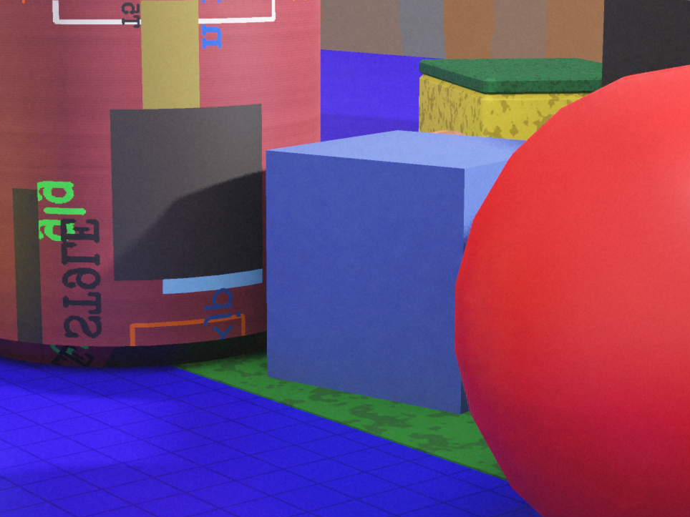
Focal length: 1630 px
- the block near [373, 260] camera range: 31.5 cm
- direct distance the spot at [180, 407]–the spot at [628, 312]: 13.9 cm
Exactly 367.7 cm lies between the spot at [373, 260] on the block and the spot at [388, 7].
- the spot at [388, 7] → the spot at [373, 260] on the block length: 367.7 cm
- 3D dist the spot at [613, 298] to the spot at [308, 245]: 13.5 cm
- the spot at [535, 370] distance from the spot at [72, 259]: 15.2 cm
